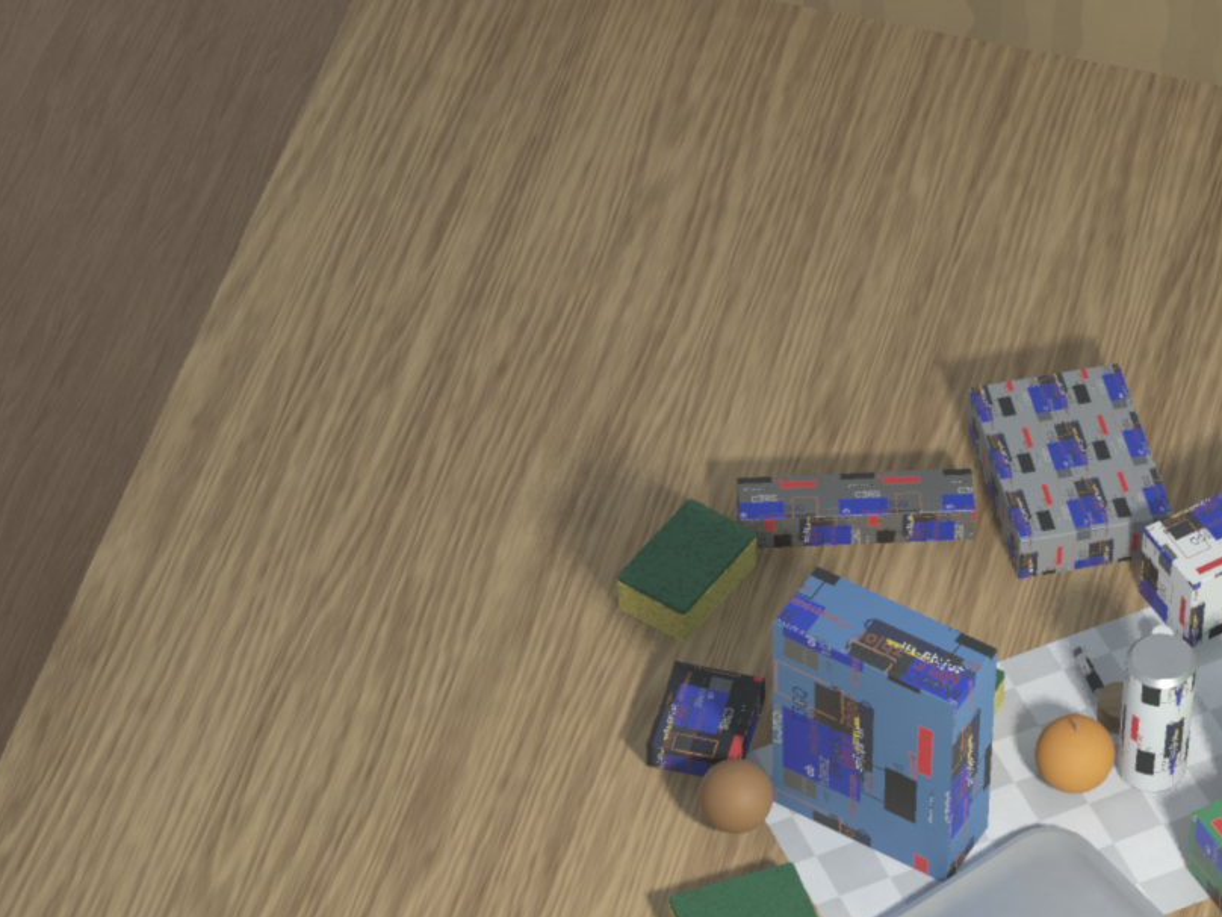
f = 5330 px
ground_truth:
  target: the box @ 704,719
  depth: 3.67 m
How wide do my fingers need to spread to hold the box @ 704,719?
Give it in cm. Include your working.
Depth ≈ 367.0 cm (as stated)
Edge pixels: (658, 712), (753, 731)
Apparent size = √((753 - 658)² + (731 - 712)²) = 97 px
Actual size = depth · apparent size / focal length = 367.0 · 97 / 5330 = 6.7 cm
